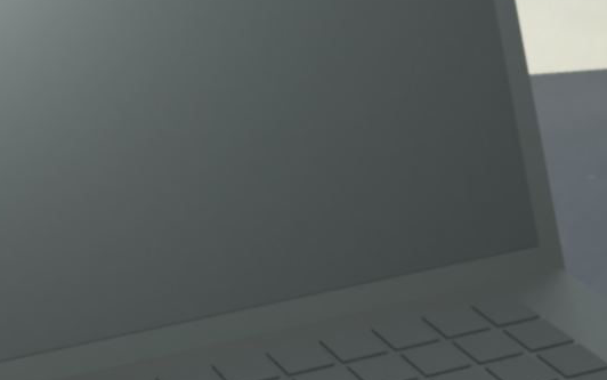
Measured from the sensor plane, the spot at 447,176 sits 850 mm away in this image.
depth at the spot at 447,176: 850 mm
